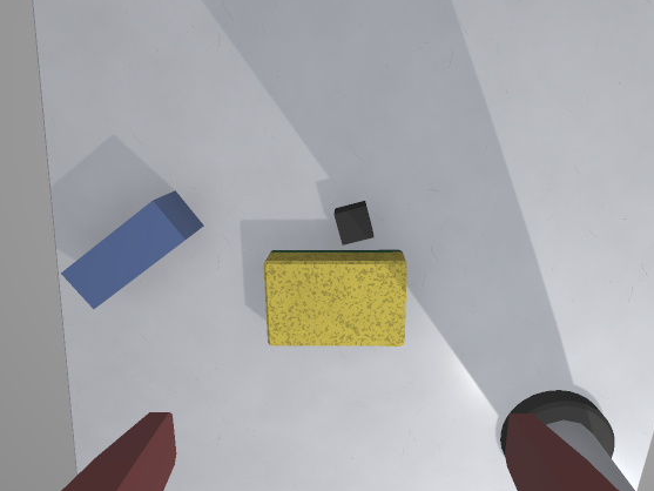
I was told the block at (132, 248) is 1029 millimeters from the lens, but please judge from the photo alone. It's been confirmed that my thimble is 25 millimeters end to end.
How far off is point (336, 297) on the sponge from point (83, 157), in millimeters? 221
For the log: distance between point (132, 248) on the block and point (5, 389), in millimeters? 1464
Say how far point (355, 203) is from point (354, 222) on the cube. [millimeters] 23
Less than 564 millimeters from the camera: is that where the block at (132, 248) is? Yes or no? Yes.
